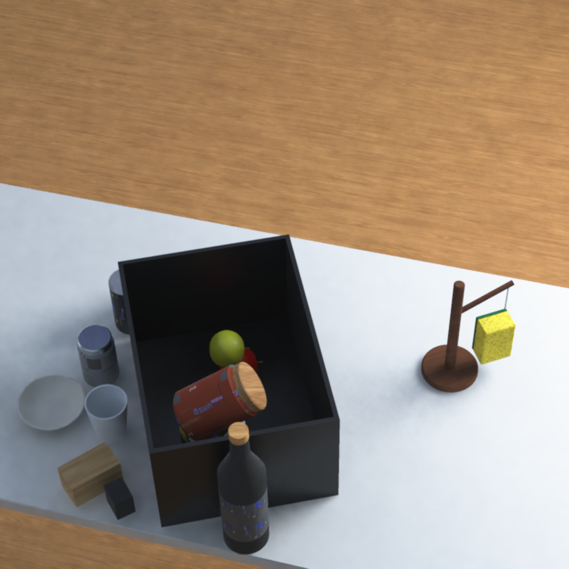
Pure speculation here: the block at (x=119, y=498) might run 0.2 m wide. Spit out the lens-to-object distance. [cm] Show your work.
Real size ≈ 4.1 cm
Edge pixels: (108, 503), (130, 493)
Size in pixels = √((130 - 108)² + (503 - 493)²) = 24 px
Focal length ≈ 1430 px
Distance = focal length · real size / size in pixels = 1430 · 4.1 / 24 = 244.3 cm
